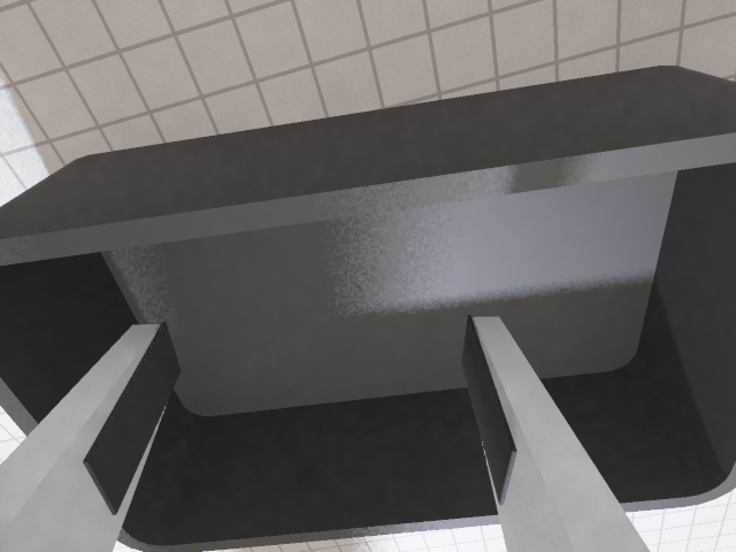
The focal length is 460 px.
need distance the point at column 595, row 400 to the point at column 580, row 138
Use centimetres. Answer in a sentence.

My estimate is 13.3 centimeters.

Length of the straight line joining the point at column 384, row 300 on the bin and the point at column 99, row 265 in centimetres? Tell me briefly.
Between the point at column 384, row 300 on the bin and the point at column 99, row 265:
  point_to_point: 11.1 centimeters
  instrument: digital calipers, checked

11.1 centimeters

